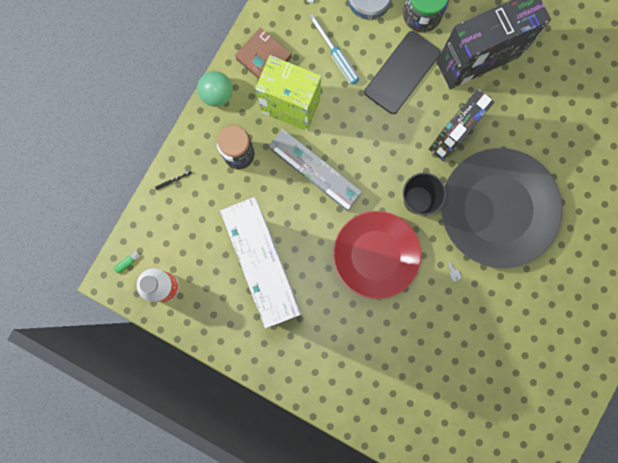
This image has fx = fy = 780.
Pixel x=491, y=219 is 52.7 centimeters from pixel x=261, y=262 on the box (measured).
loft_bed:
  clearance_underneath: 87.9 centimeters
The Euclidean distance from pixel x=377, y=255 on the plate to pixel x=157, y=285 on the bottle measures 41.3 centimeters.
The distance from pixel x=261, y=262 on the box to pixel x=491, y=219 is 52.7 centimeters.
